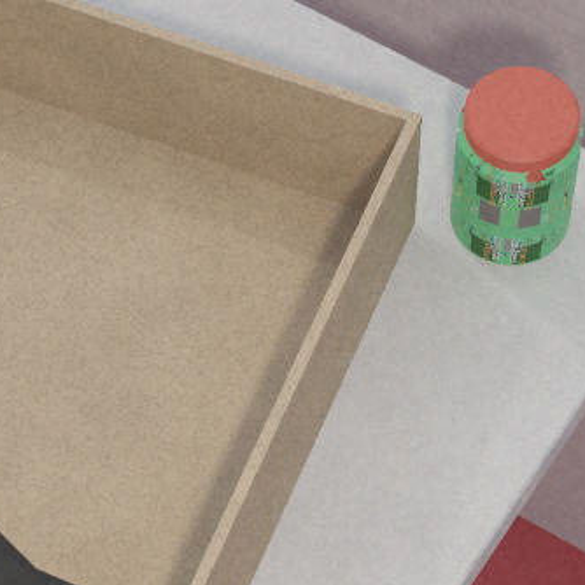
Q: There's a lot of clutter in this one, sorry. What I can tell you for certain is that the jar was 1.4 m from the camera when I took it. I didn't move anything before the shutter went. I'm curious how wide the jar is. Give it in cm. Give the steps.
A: Depth ≈ 140.0 cm (from the question)
Endpoints: (456, 157), (574, 174)
Apparent size = sqrt((574 - 456)^2 + (174 - 157)^2) = 119 px
Focal length ≈ 2800 px
Actual size = depth * apparent size / focal length = 140.0 * 119 / 2800 = 6.0 cm
